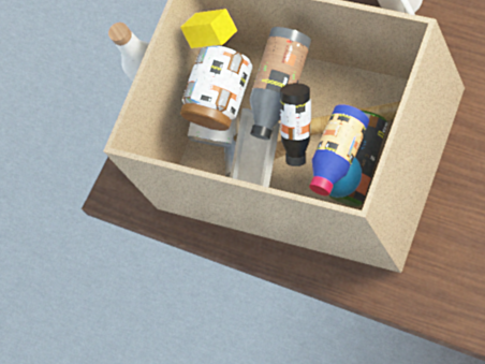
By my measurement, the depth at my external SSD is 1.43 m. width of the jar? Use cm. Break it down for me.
Distance ≈ 233.4 cm
Endpoints: (190, 79), (242, 96)
Size in pixels = sqrt((242 - 190)^2 + (96 - 79)^2) = 55 px
Focal length ≈ 1620 px
True size = distance * size in pixels / focal length = 233.4 * 55 / 1620 = 7.9 cm
